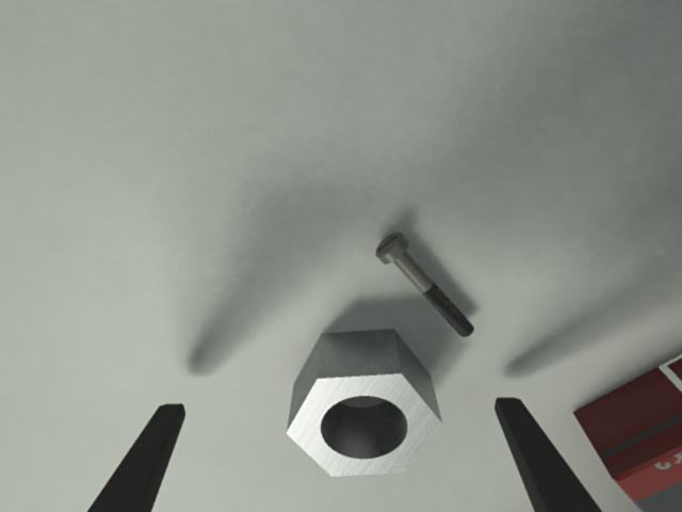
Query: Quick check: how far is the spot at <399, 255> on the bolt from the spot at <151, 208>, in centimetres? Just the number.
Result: 5.6
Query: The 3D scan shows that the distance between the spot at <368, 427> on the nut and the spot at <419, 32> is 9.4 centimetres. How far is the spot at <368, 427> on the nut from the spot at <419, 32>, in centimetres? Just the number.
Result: 9.4
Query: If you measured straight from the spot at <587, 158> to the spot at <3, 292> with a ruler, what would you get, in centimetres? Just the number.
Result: 13.8
